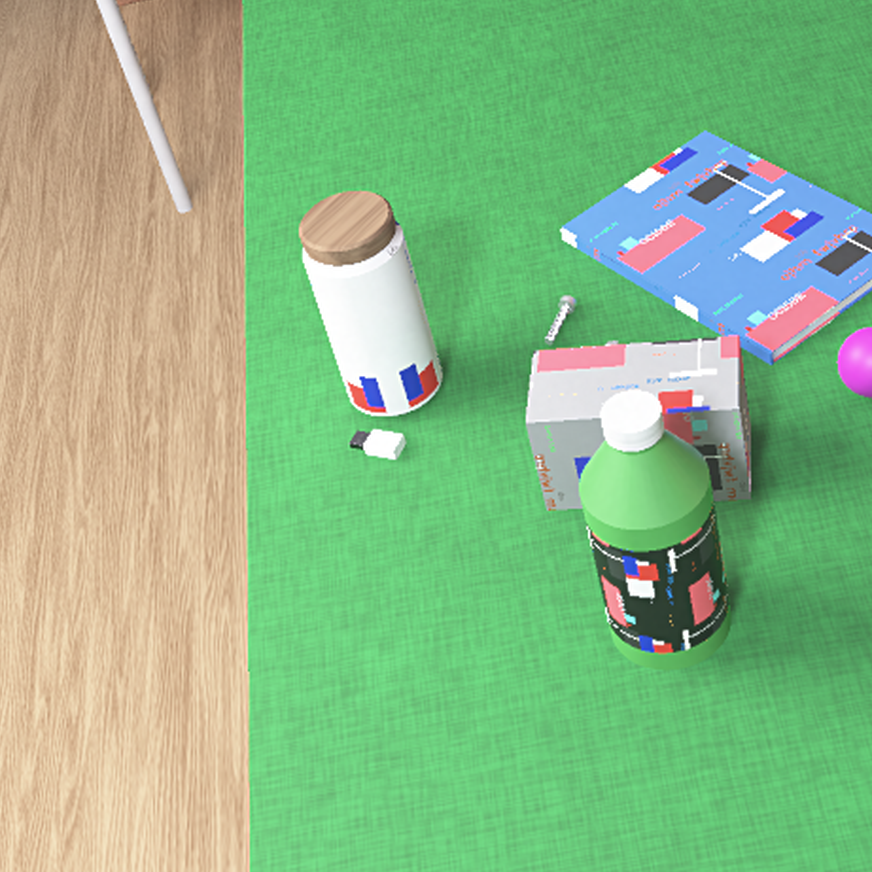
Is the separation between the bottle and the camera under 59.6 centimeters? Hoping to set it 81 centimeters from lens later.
No
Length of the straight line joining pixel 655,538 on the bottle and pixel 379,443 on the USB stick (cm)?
28.2
